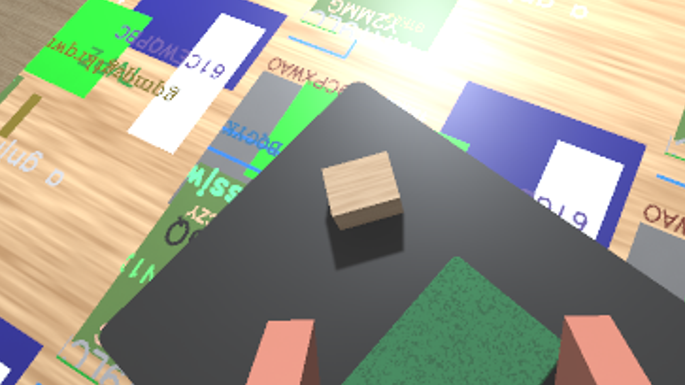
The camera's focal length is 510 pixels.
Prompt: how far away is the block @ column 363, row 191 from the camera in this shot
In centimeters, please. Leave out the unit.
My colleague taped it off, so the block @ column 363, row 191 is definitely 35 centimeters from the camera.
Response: 35

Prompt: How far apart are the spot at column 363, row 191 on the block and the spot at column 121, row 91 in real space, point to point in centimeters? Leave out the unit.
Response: 24.7

